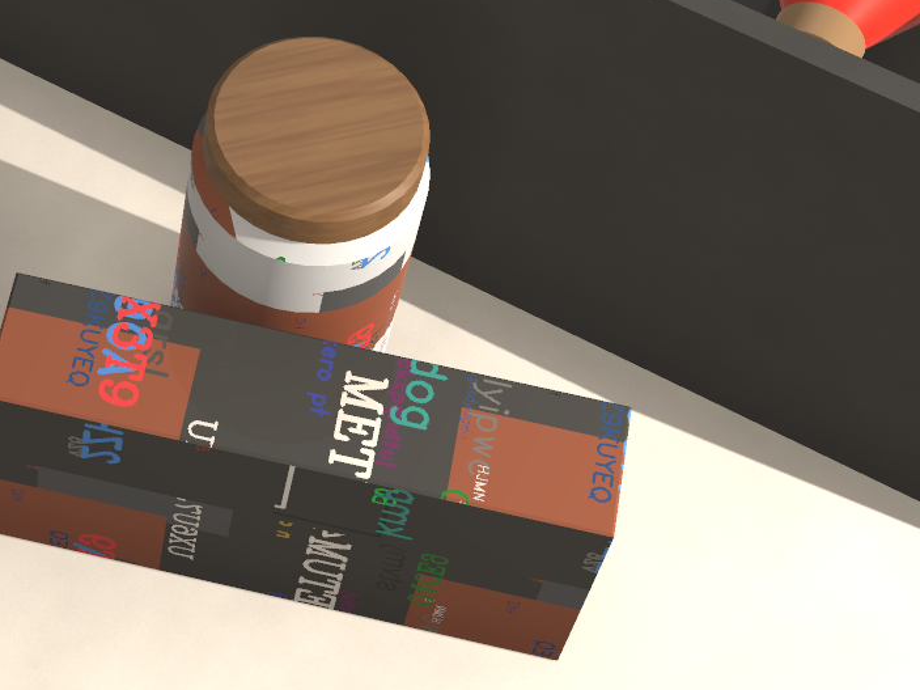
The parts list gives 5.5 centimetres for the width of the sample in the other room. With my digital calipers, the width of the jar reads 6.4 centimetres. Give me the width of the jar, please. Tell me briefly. That's given as 6.4 centimetres.
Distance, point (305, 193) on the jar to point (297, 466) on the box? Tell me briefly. I get 7.5 centimetres.
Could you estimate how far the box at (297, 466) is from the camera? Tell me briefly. It's 75.8 centimetres away.
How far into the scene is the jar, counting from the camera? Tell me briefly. It's 74.4 centimetres away.
